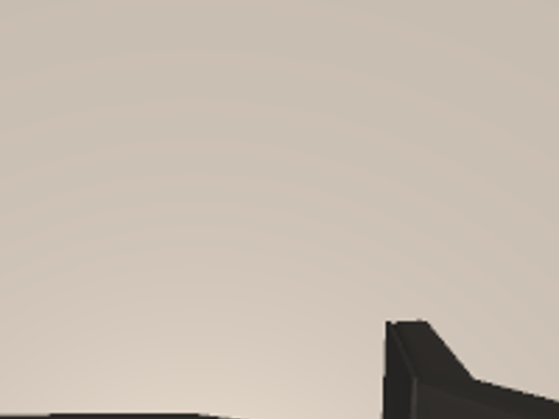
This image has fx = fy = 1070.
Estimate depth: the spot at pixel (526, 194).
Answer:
8.4 in.
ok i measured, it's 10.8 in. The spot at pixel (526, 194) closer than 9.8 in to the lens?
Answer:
No.
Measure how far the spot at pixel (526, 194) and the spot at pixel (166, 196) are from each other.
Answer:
3.6 in.
